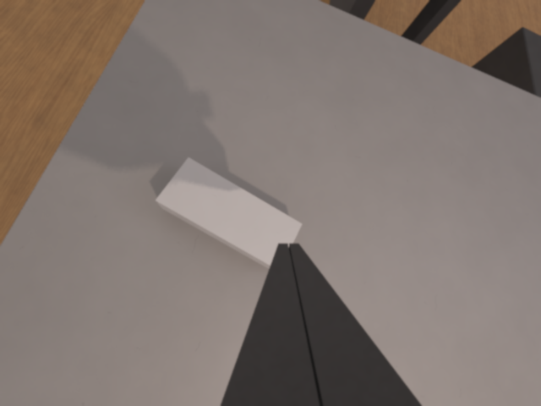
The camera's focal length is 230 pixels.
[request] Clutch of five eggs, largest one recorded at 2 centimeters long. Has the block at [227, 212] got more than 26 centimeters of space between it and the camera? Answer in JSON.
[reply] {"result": false}
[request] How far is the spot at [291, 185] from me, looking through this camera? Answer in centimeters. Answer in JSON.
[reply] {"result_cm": 26}
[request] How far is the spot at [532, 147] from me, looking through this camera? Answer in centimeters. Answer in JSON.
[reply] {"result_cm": 38}
